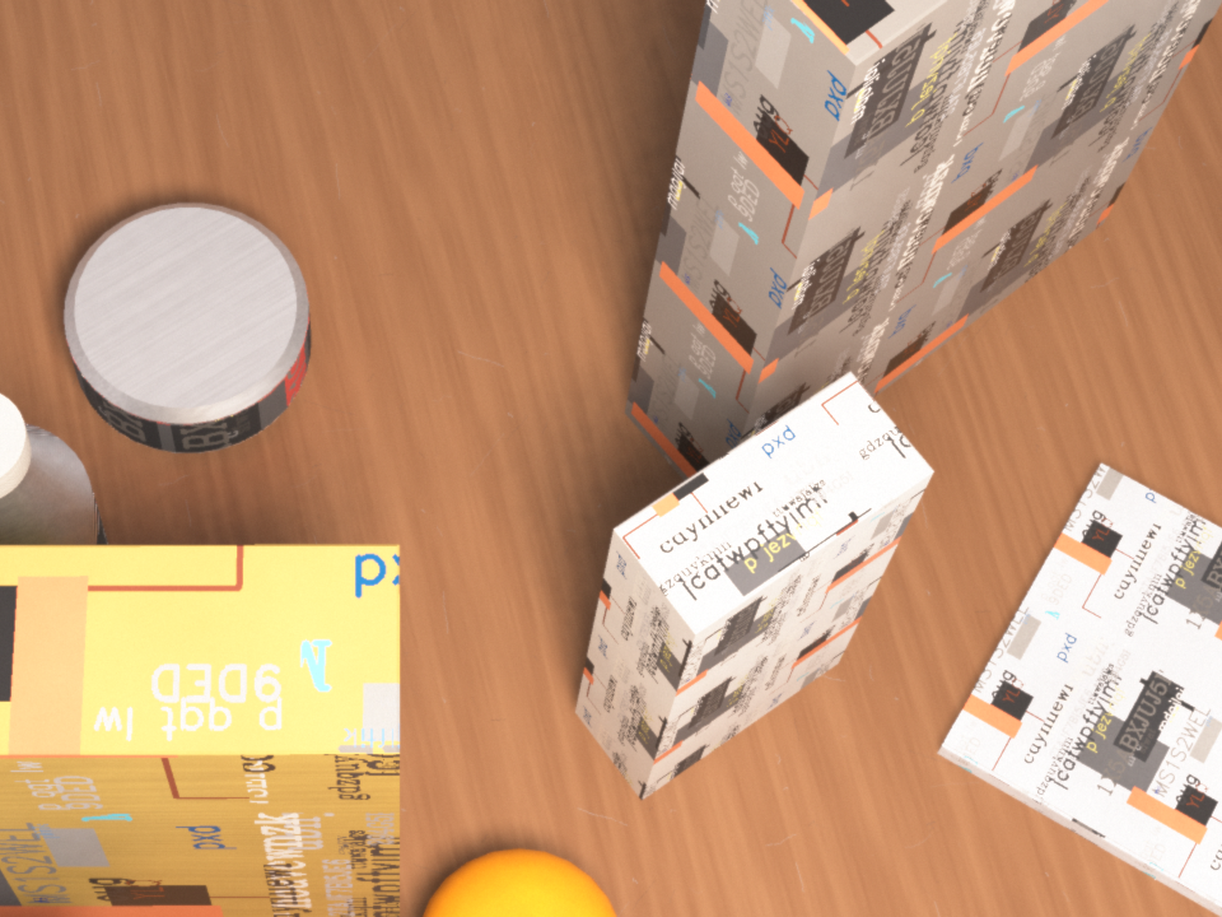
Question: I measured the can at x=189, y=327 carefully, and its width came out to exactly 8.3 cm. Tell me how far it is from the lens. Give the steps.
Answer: Real size = 8.3 cm (as stated)
Opposite edges: (68, 345), (308, 311)
Size in the image = √((308 - 68)² + (345 - 311)²) = 242 px
Focal length ≈ 2620 px
Depth = focal length × real size / size in the image = 2620 × 8.3 / 242 = 89.9 cm
